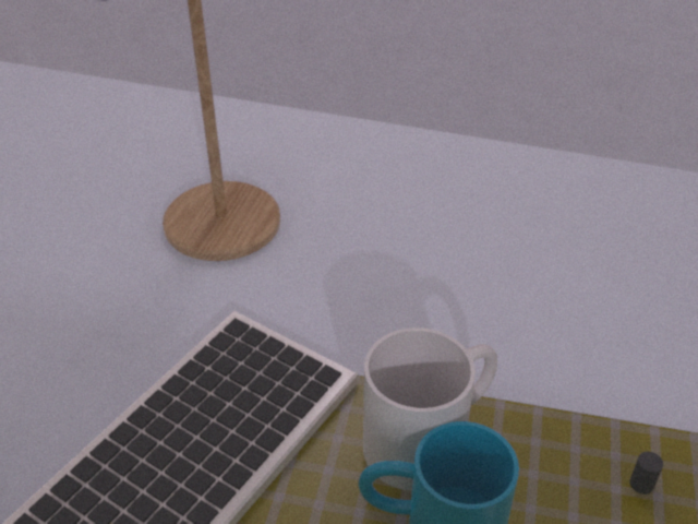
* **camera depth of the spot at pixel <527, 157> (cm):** 94.4
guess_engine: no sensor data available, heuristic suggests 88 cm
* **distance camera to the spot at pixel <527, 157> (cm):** 94.4
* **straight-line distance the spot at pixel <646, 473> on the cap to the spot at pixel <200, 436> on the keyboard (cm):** 32.5
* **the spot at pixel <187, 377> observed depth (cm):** 68.7
